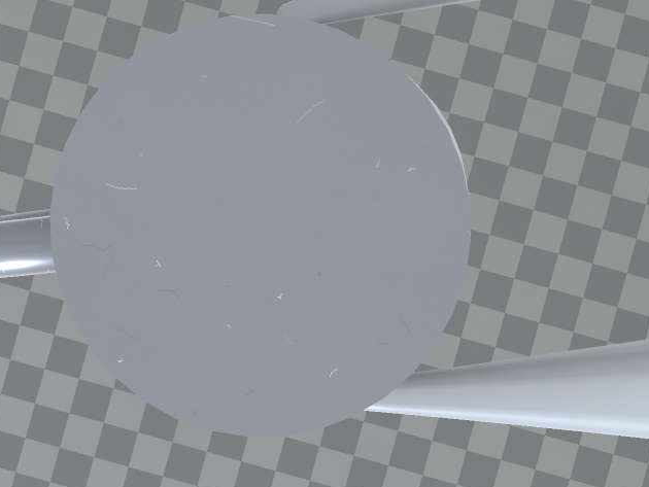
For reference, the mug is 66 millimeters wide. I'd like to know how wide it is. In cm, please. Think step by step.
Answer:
True span = 6.6 cm, as given
So the width is 6.6 cm.
